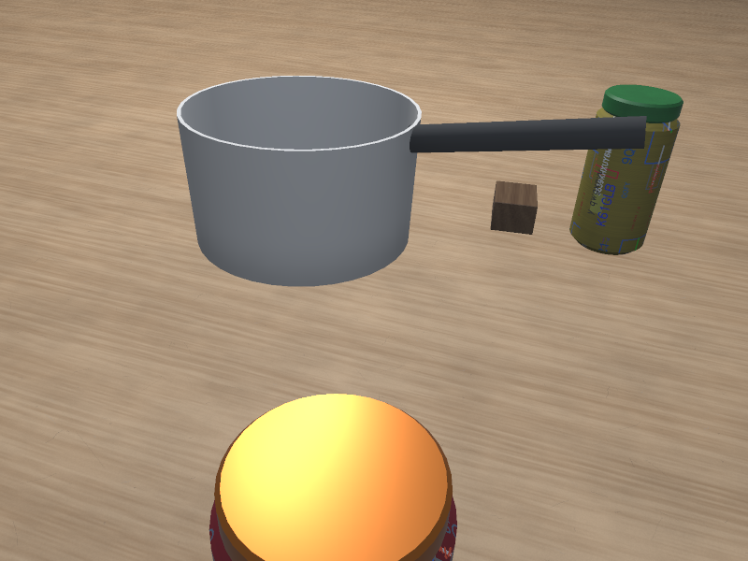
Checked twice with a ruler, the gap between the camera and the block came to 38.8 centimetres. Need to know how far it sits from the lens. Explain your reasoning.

Depth ≈ 38.8 cm (as stated)
There's nothing to calculate: the depth is 38.8 cm.
